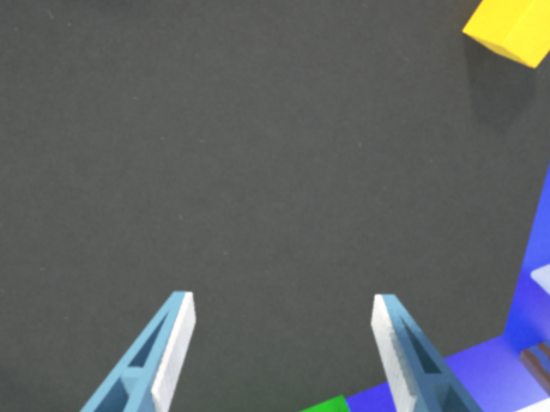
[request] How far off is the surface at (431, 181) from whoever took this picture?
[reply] 44.4 centimetres
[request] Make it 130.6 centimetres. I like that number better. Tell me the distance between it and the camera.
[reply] 44.4 centimetres
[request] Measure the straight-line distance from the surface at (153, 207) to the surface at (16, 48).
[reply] 16.6 centimetres
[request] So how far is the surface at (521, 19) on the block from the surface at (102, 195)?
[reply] 37.8 centimetres
